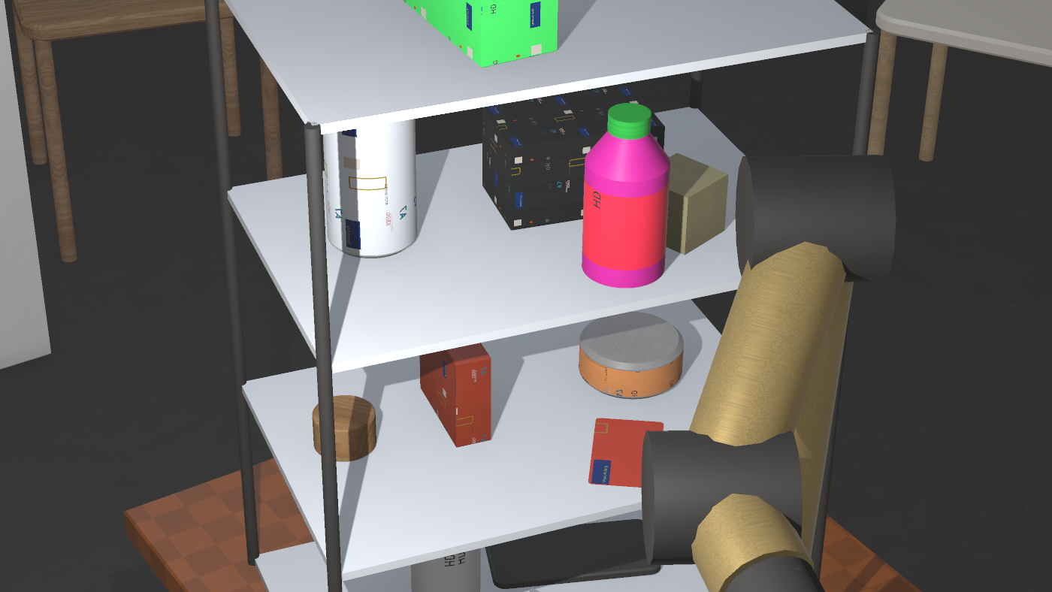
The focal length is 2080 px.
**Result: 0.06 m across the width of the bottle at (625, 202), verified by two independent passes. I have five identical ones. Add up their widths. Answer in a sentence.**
It works out to 0.3 m.

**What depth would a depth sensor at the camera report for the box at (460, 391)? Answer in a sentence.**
It's 1.63 m away.

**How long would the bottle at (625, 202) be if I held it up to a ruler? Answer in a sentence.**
It's 0.13 m long.

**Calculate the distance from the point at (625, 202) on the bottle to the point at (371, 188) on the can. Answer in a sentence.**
It comes to 0.19 m.

